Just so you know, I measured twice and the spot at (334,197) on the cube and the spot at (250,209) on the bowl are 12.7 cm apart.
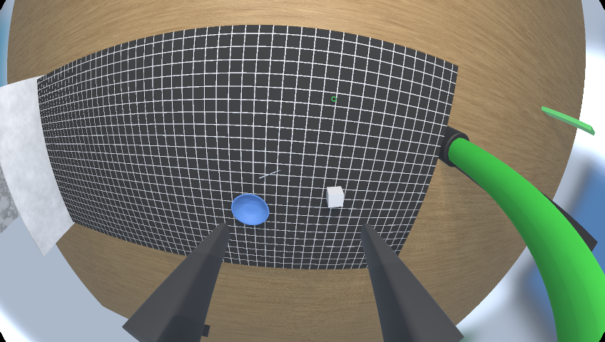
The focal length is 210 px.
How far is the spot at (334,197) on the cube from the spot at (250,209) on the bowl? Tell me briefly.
I get 12.7 cm.
